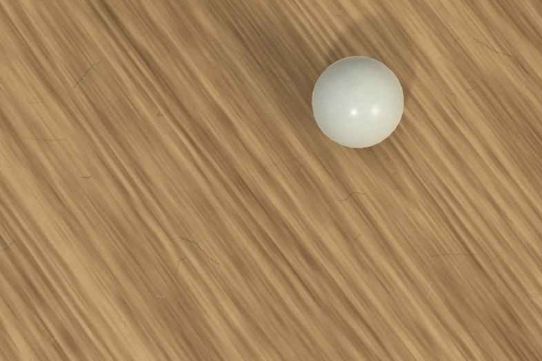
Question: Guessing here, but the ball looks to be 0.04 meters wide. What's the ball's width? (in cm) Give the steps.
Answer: Distance from the camera ≈ 101.5 cm
Edge pixels: (323, 71), (391, 131)
Size in pixels = √((391 - 323)² + (131 - 71)²) = 91 px
Focal length ≈ 2210 px
Actual size = distance from the camera × size in pixels / focal length = 101.5 × 91 / 2210 = 4.2 cm
